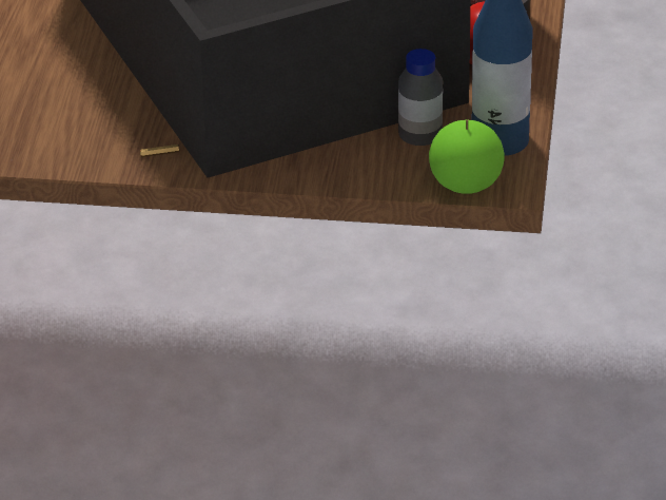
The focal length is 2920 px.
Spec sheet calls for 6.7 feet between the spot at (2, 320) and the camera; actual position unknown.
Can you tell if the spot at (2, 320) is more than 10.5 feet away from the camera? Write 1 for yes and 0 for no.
1

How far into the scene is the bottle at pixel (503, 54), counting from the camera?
The camera is 9.6 feet from the bottle at pixel (503, 54).

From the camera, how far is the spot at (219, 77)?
It's roughly 9.6 feet from the lens.

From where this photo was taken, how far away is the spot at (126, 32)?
10.2 feet from the camera.

